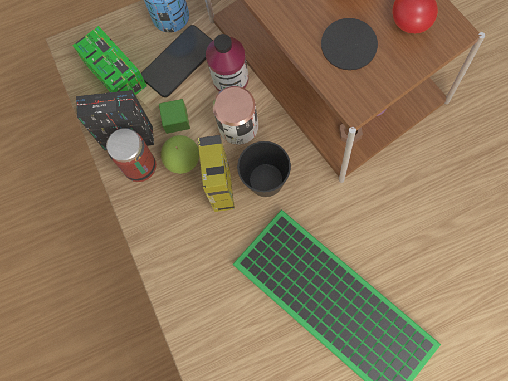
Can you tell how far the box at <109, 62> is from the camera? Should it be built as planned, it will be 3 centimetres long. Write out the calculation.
Real size ≈ 13.9 cm
Edges: (84, 36), (136, 94)
Apparent size = √((136 - 84)² + (94 - 36)²) = 78 px
Focal length ≈ 720 px
Depth = focal length × real size / apparent size = 720 × 13.9 / 78 = 128.3 cm
